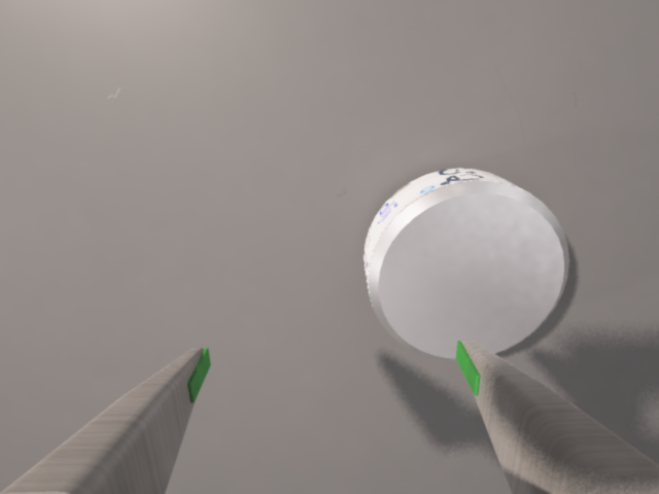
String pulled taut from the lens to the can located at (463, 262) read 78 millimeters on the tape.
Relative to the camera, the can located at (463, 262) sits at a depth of 78 millimeters.
